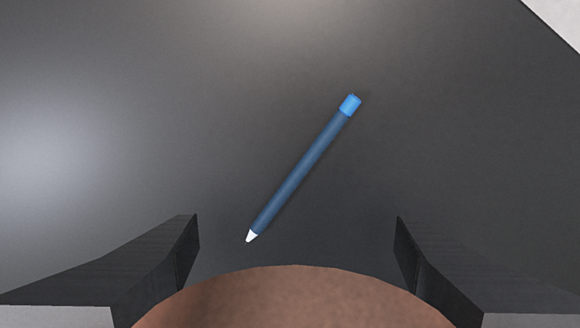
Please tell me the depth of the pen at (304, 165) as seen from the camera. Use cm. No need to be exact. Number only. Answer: 22
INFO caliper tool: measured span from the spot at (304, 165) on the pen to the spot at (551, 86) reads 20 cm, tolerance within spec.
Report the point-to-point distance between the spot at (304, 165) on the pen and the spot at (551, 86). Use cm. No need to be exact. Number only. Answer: 20
